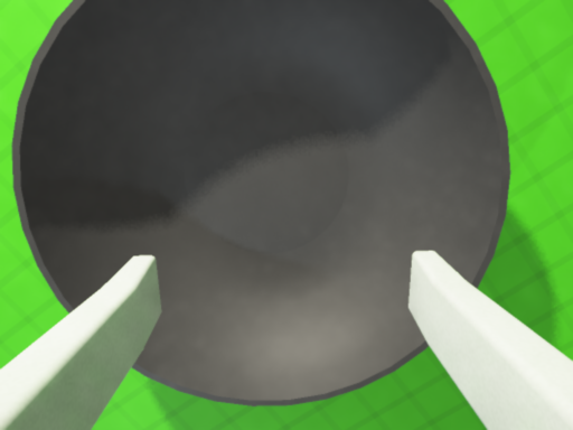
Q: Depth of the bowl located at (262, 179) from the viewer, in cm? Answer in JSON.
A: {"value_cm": 21.5}
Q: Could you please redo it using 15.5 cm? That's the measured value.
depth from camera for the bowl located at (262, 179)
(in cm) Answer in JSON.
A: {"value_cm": 15.5}
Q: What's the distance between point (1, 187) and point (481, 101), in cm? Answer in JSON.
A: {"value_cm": 15.7}
